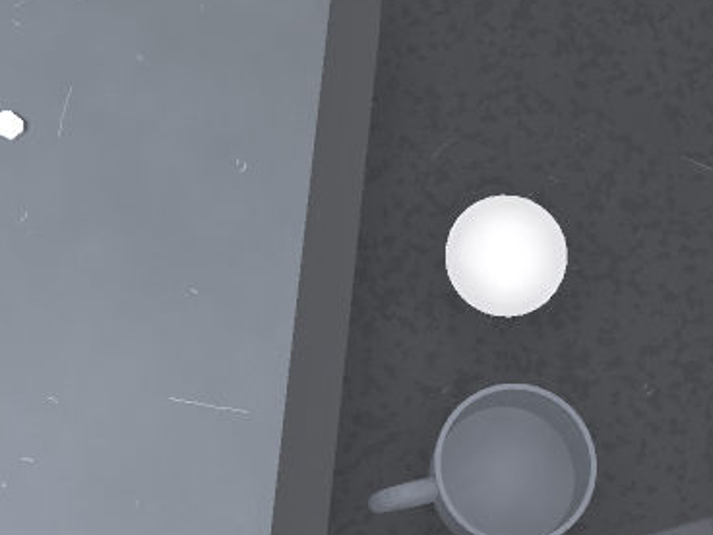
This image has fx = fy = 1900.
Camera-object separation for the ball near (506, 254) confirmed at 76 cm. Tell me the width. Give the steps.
Distance from the camera ≈ 76.0 cm, as given
Opposite edges: (446, 255), (566, 255)
Apparent span = 566 - 446 = 120 px
Physical span = distance from the camera · apparent span / focal length = 76.0 · 120 / 1900 = 4.8 cm
